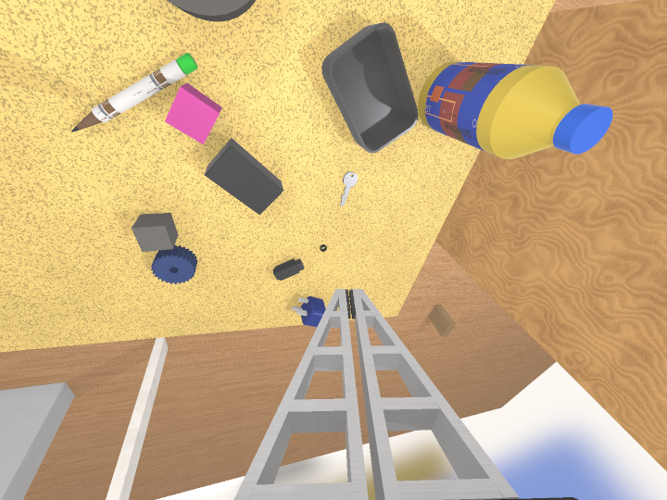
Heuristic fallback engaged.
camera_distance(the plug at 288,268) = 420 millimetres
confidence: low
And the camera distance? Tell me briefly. Estimated at 374 millimetres.
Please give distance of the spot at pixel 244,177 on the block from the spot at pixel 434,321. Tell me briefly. ~2190 millimetres
